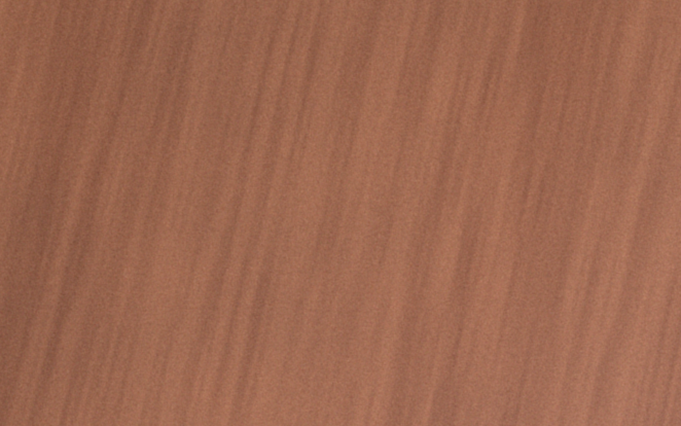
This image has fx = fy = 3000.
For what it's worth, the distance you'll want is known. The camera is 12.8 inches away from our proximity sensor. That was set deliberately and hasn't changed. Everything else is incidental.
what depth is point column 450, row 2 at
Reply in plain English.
15.2 inches or so.
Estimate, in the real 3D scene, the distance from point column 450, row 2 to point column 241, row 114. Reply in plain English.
About 1.2 inches, straight-line.
